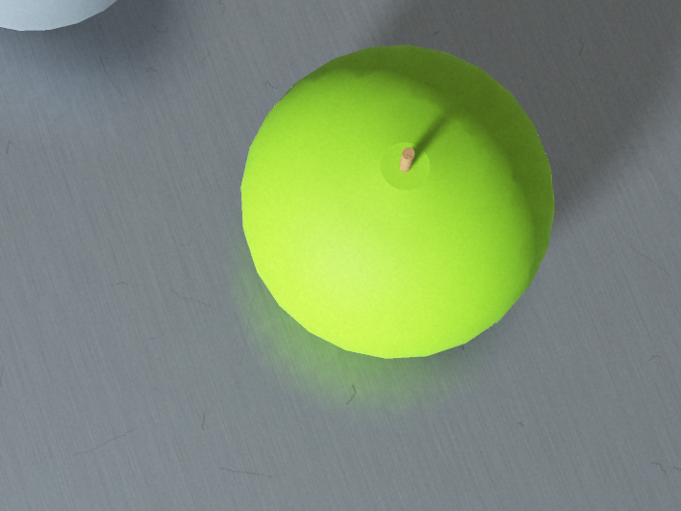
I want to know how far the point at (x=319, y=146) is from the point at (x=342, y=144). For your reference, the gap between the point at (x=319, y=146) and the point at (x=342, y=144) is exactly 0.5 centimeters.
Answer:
0.5 centimeters
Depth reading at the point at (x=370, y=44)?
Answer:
35.8 centimeters
